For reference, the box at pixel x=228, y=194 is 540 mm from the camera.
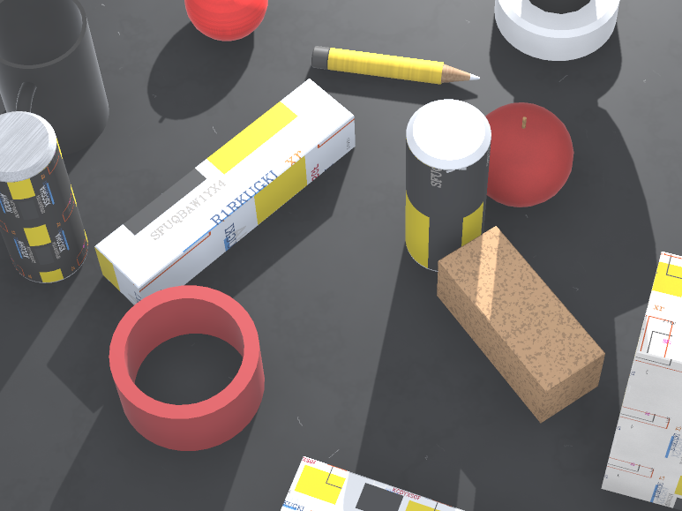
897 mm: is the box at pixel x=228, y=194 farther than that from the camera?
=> No
